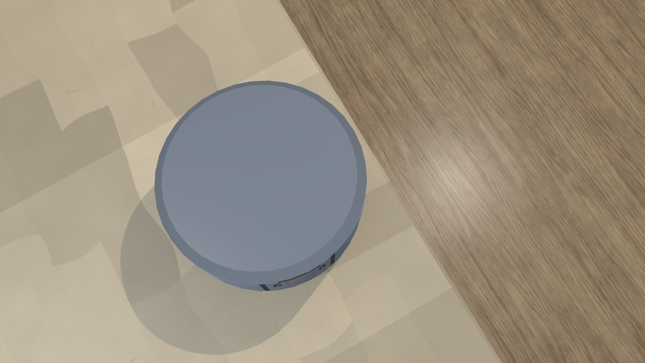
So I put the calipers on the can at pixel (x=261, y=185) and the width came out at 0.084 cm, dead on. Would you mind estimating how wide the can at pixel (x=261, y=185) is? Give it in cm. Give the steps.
0.084 cm can't be right, so I'll go by the picture.
Depth ≈ 22.0 cm
Endpoints: (167, 136), (355, 230)
Span in the image = √((355 − 167)² + (230 − 136)²) = 210 px
Focal length ≈ 560 px
True span = depth × span in the image ÷ focal length = 22.0 × 210 ÷ 560 = 8.2 cm
